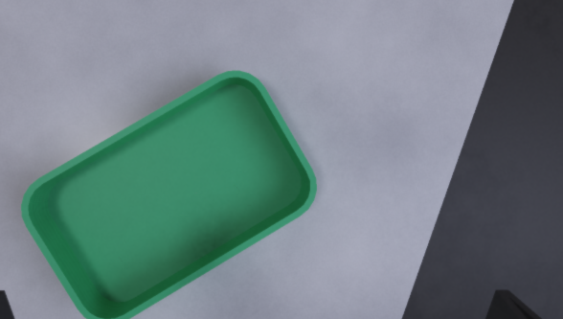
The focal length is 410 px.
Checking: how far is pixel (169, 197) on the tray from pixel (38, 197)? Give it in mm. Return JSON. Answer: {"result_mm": 62}
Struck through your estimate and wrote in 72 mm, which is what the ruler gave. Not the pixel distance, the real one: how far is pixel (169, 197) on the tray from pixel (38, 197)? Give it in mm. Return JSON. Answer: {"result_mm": 72}
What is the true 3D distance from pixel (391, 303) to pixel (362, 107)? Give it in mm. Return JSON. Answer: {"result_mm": 125}
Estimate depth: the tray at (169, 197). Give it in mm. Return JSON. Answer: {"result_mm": 244}
